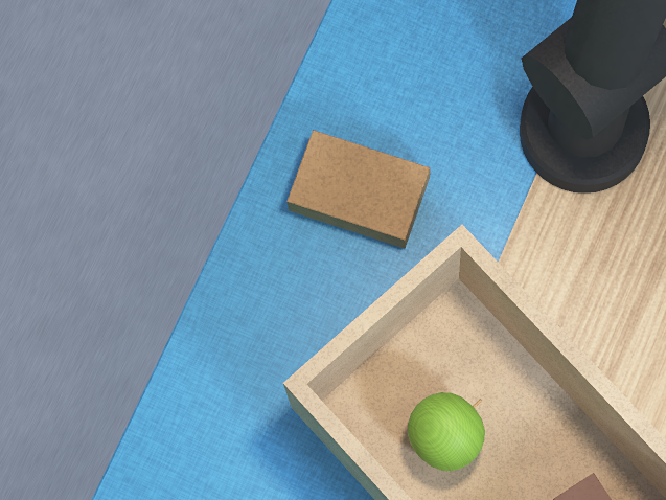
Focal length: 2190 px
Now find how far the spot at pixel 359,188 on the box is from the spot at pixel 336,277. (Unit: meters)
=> About 0.08 m
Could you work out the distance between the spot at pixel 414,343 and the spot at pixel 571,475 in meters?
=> About 0.18 m
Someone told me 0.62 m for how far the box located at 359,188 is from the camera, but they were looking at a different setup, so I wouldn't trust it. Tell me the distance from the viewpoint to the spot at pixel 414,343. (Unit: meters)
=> About 1.93 m
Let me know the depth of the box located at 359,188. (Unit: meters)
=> About 1.94 m
